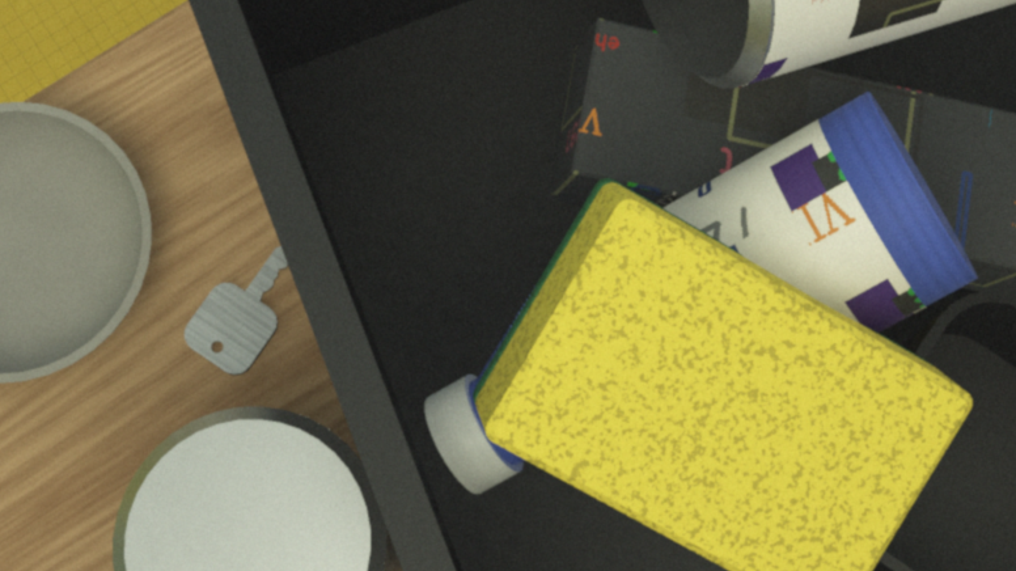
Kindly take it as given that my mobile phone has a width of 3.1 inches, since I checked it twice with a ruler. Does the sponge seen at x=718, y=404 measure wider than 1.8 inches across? Yes
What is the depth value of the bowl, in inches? Around 26.1 inches.
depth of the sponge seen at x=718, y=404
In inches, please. About 18.9 inches.
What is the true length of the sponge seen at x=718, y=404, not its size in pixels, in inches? Maybe 4.2 inches.
